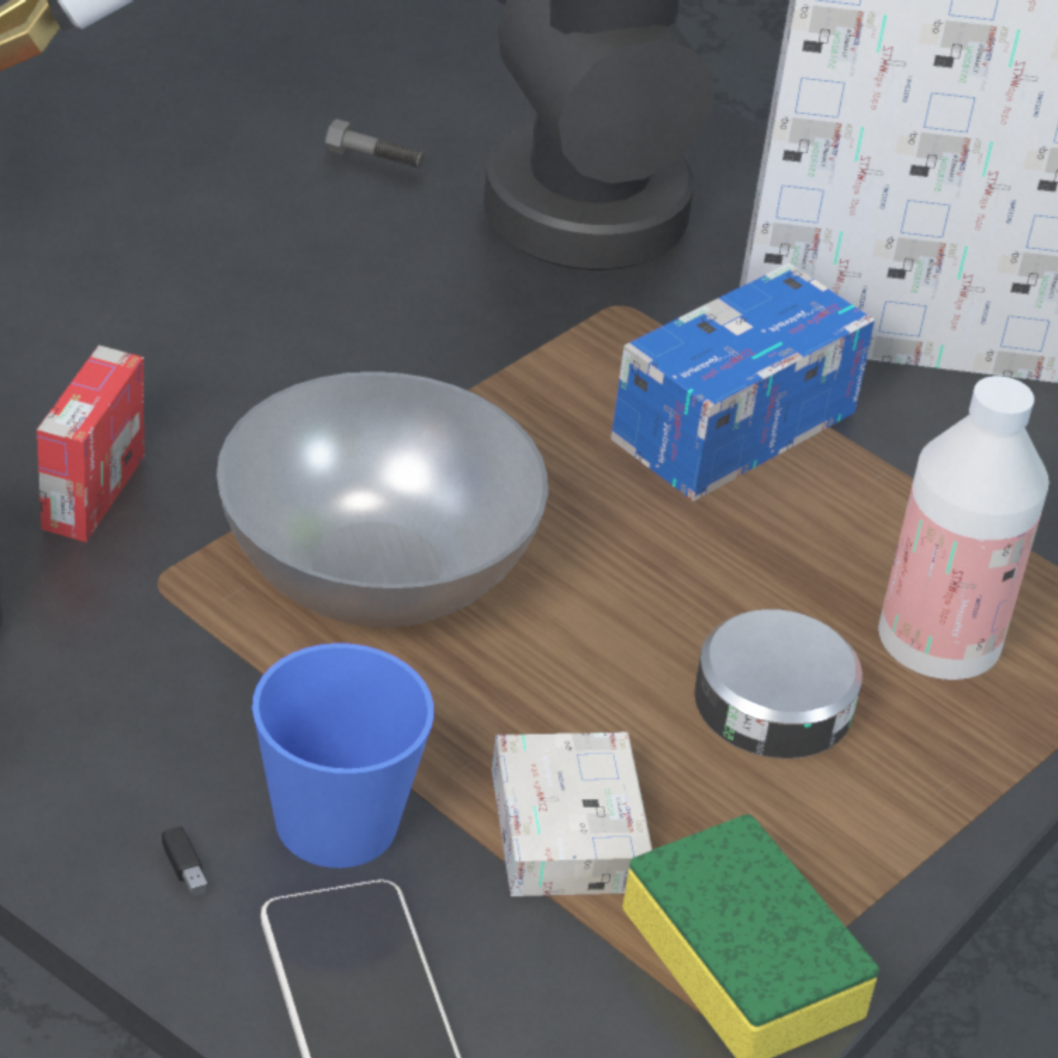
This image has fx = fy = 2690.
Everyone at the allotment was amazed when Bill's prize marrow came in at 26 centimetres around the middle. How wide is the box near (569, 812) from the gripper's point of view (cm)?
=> 7
